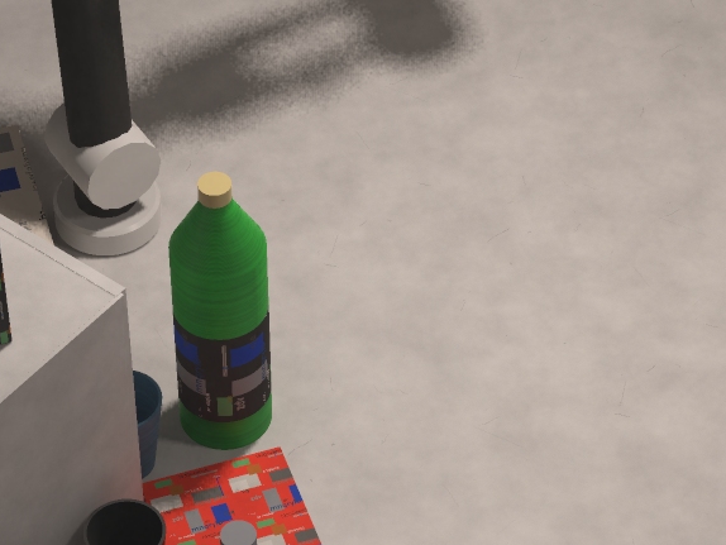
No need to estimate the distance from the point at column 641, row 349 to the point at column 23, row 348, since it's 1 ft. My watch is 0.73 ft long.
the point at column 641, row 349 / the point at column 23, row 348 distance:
1 ft
